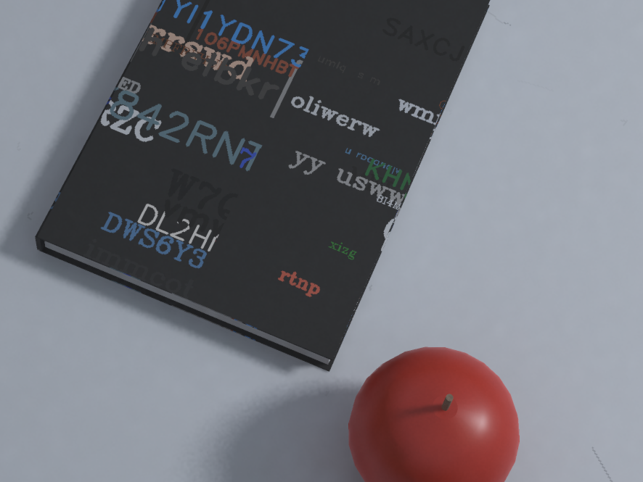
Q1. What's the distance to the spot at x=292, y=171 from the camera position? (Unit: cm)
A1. About 66.7 cm from the camera.

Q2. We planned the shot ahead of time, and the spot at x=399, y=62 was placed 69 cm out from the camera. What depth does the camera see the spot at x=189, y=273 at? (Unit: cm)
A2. That's 64.6 cm.

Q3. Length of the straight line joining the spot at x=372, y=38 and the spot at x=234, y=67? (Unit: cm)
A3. It comes to 5.7 cm.

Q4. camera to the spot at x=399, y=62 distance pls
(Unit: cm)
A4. No need to estimate: it's 69 cm.

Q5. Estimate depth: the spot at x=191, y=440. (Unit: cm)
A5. The depth is 63.4 cm.

